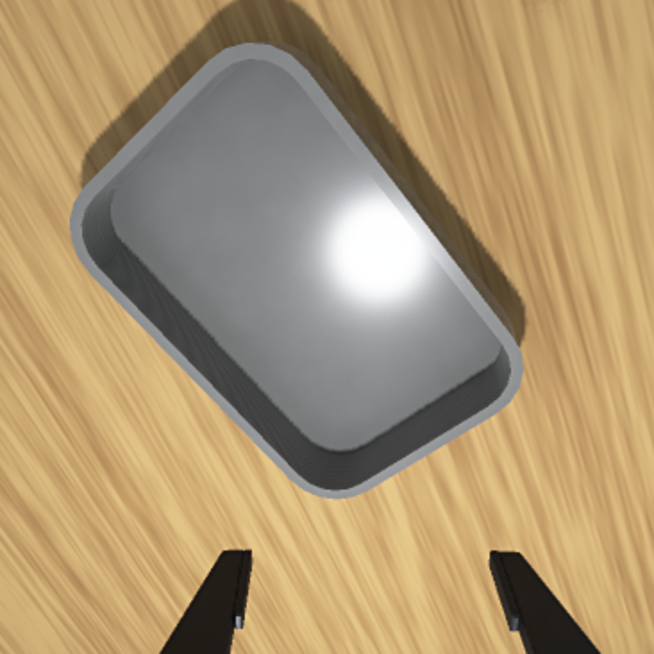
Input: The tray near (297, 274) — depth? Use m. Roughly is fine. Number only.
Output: 0.39
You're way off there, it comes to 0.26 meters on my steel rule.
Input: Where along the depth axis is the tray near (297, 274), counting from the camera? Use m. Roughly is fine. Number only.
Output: 0.26
